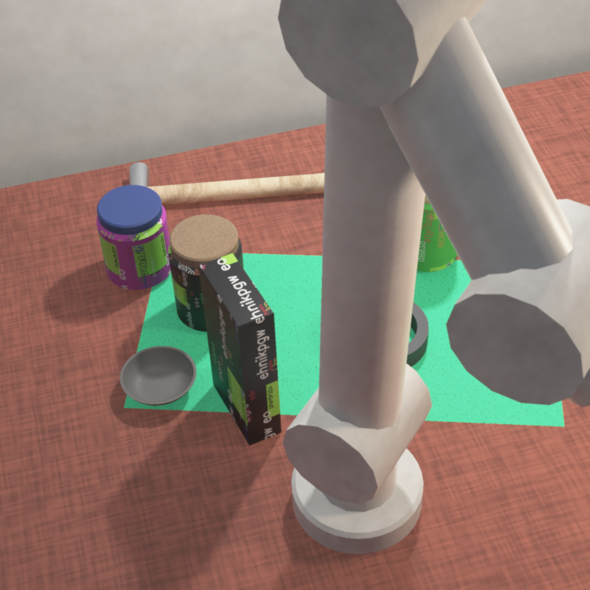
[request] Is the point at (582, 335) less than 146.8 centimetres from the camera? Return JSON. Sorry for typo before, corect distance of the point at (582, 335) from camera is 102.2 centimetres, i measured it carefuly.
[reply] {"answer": true}
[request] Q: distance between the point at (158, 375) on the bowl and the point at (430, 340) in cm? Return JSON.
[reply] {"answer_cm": 42.9}
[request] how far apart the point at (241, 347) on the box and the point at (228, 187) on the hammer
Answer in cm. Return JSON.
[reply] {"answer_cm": 57.6}
